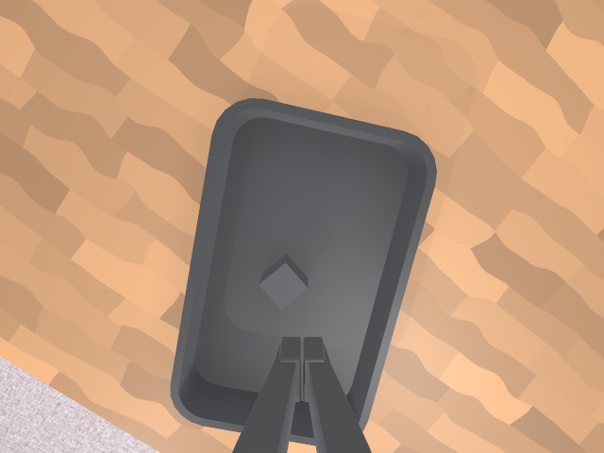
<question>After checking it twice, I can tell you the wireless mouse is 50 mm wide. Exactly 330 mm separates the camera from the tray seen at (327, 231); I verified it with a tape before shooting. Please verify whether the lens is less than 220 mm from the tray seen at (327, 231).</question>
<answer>No.</answer>
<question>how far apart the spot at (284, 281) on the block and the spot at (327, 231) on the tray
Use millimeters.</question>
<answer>66</answer>
